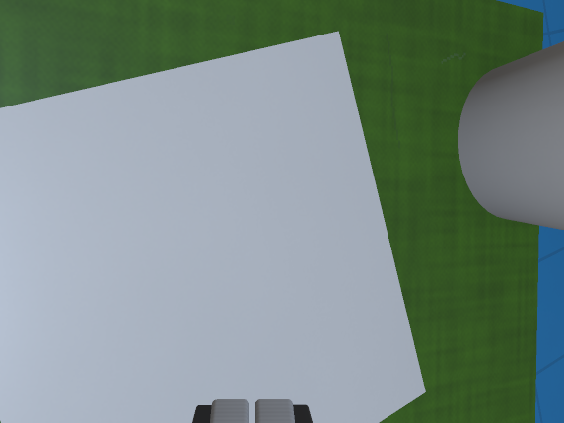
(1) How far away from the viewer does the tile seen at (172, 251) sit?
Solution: In camera coordinates, the tile seen at (172, 251) has a depth of 5 inches.
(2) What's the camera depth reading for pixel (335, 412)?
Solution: The depth at pixel (335, 412) is 5.9 inches.
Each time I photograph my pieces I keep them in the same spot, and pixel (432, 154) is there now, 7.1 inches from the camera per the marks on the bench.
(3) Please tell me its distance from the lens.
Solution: The depth at pixel (432, 154) is 7.1 inches.
